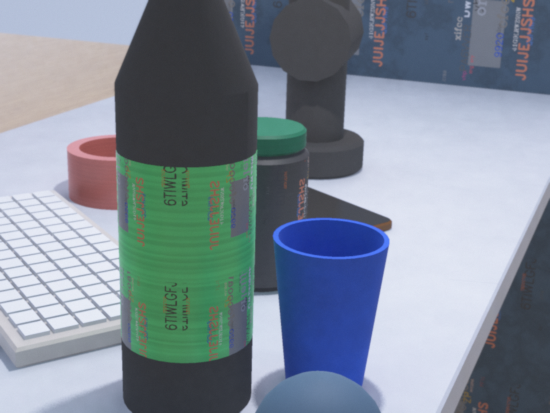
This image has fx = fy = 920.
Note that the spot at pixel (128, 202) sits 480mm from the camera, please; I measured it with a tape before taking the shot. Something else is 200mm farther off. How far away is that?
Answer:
680mm.
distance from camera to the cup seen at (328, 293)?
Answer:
511mm.
